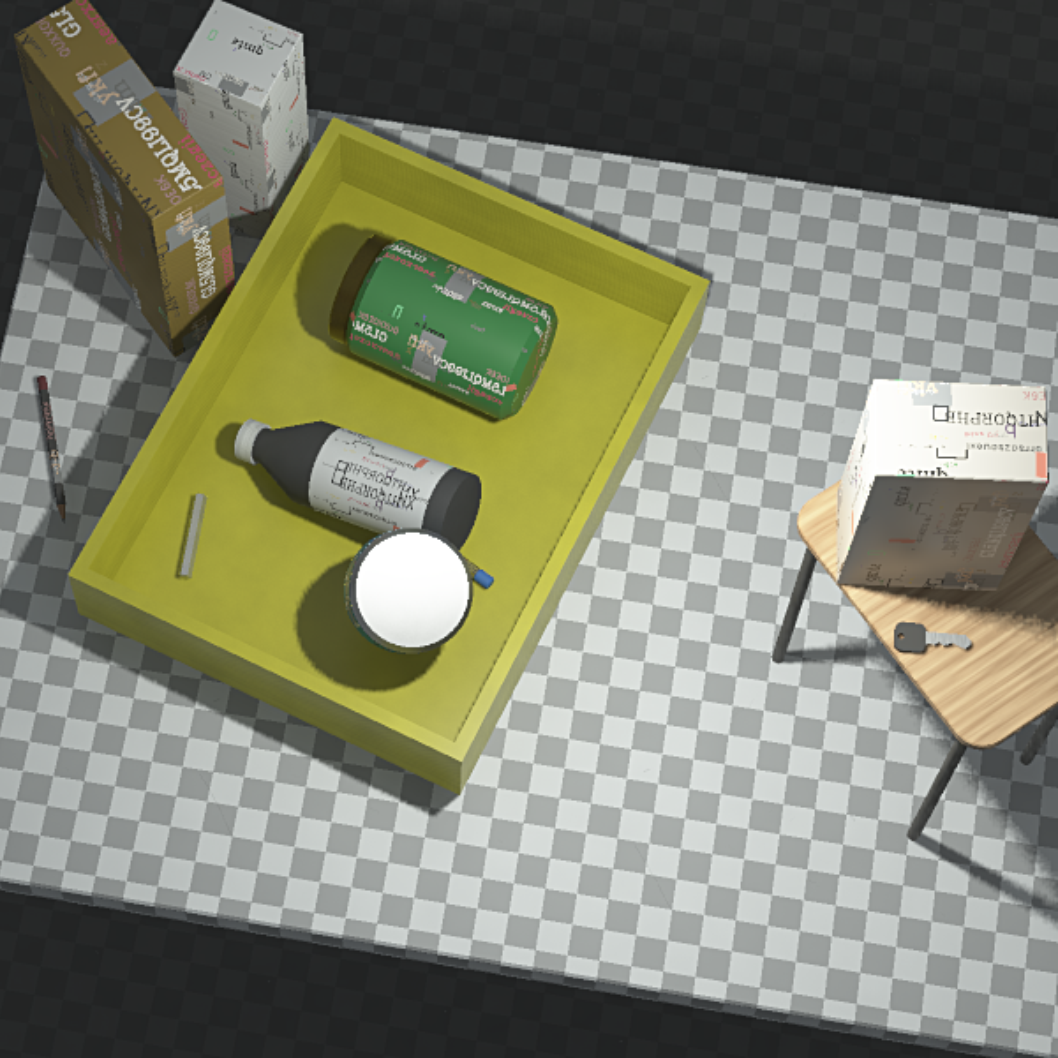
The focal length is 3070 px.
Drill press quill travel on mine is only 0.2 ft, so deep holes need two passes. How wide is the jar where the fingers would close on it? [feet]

0.3

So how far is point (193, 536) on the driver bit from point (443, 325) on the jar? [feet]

0.8

